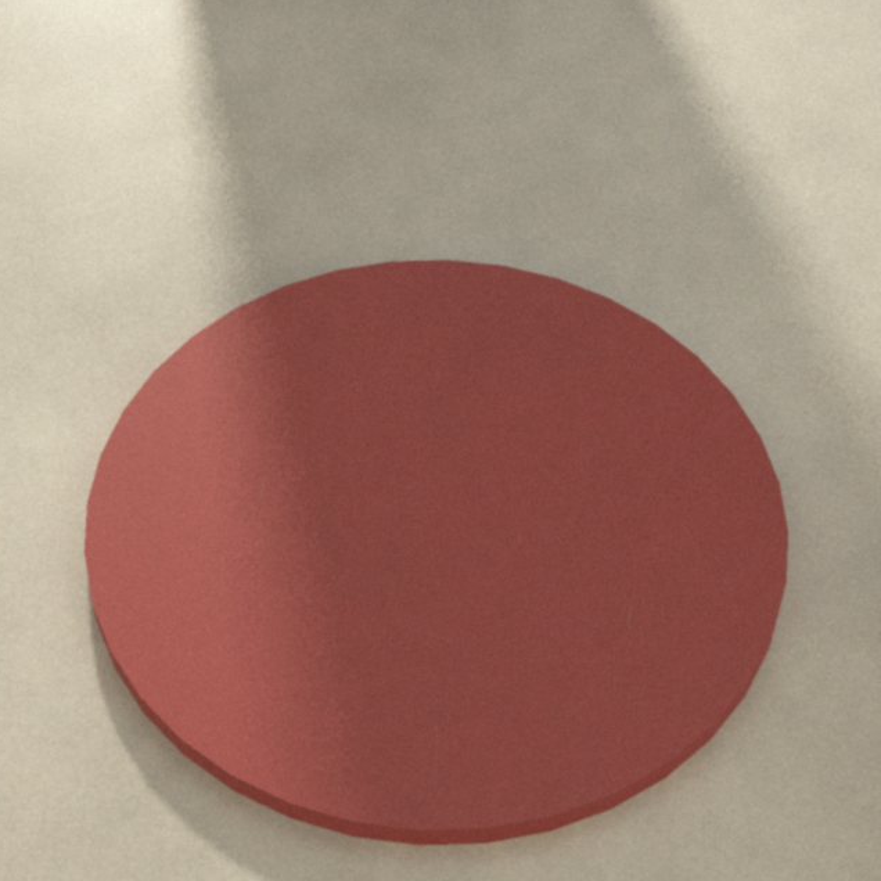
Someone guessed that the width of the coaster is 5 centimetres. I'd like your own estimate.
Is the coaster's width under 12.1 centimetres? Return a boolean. True
